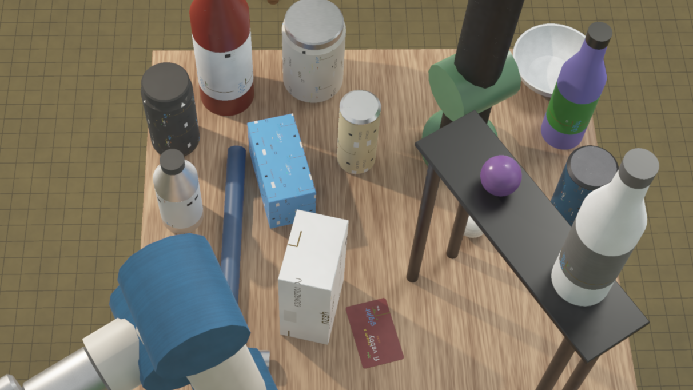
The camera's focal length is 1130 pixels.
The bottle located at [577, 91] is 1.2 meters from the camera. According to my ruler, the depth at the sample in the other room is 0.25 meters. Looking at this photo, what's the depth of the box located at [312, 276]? 1.1 meters
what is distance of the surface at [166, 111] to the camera 1.2 meters
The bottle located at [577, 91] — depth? 1.2 meters
